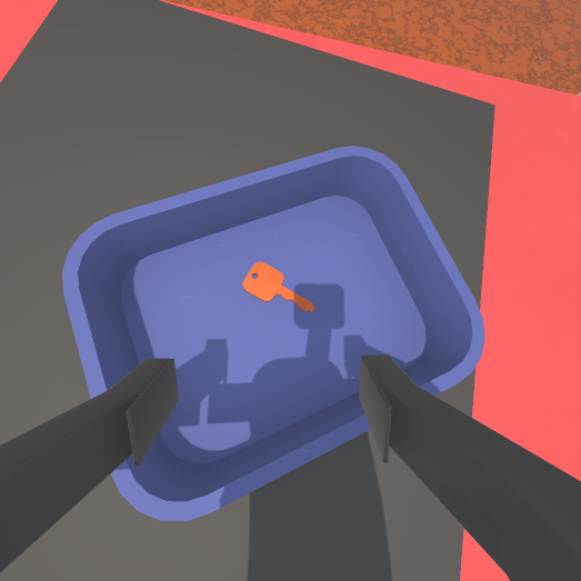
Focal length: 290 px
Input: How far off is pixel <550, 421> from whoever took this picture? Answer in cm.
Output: The depth of pixel <550, 421> is 19.6 cm.
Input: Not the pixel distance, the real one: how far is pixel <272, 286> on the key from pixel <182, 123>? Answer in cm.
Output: The Euclidean distance from pixel <272, 286> on the key to pixel <182, 123> measures 14.6 cm.
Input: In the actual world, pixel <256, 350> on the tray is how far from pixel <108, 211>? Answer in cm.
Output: Straight-line distance, pixel <256, 350> on the tray to pixel <108, 211>: 13.8 cm.
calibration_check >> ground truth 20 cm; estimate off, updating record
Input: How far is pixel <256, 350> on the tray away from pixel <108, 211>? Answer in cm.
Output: Measured in 3D, the distance from pixel <256, 350> on the tray to pixel <108, 211> is 20 cm.
